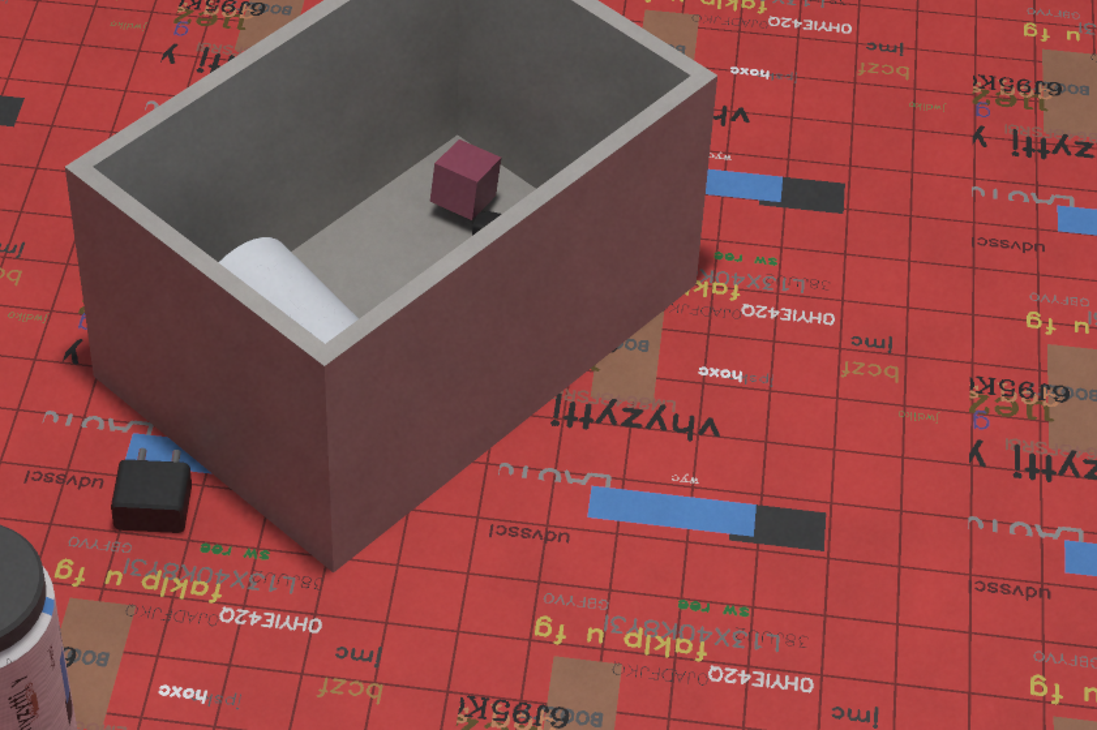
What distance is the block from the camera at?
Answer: 159 cm
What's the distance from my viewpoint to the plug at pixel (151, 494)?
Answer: 145 cm
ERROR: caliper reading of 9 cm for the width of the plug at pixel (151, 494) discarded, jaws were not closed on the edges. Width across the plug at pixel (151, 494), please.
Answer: 4 cm
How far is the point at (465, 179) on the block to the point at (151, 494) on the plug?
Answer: 28 cm
